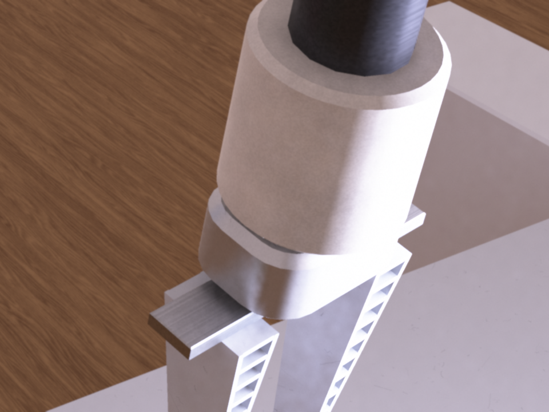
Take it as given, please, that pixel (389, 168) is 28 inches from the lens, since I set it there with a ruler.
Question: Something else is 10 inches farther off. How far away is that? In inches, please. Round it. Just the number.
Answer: 38

